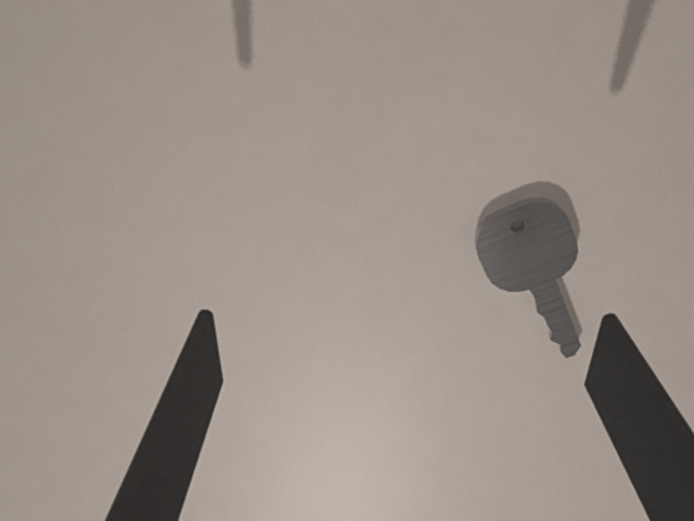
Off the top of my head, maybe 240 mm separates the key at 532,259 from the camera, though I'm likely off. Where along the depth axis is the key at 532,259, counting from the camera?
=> 161 mm
